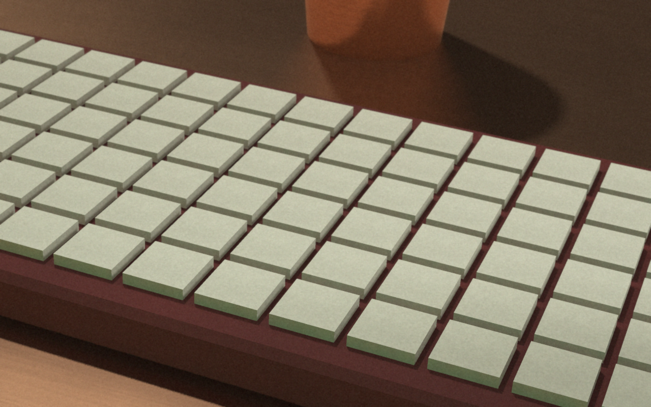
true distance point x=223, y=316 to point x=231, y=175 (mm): 64
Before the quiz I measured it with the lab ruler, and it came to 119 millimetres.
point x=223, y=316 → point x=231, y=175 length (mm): 119
